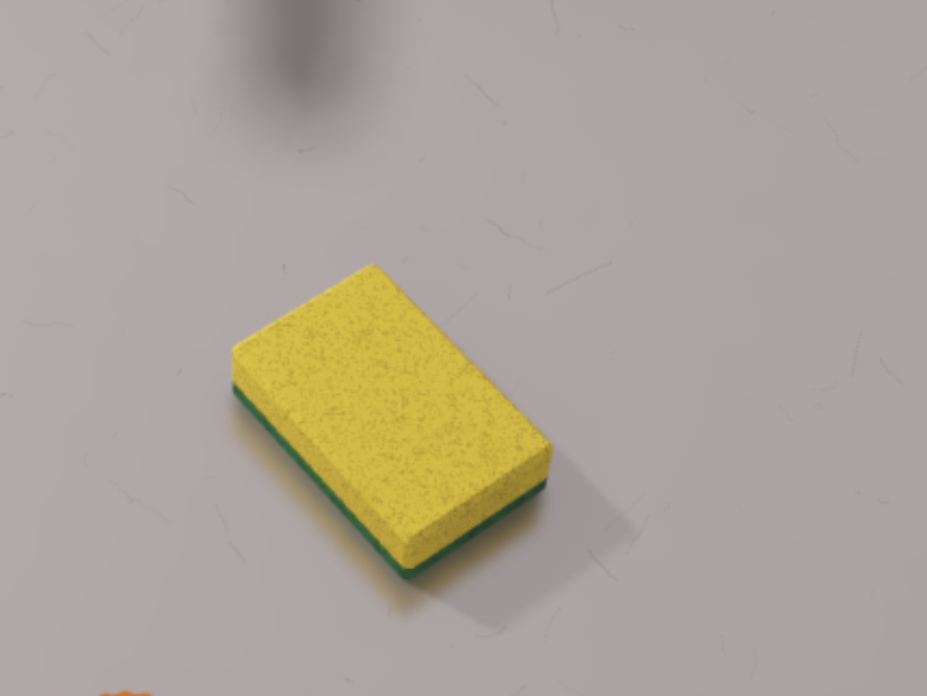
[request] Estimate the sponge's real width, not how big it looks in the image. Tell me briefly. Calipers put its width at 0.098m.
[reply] The true width of the sponge is 0.098m.
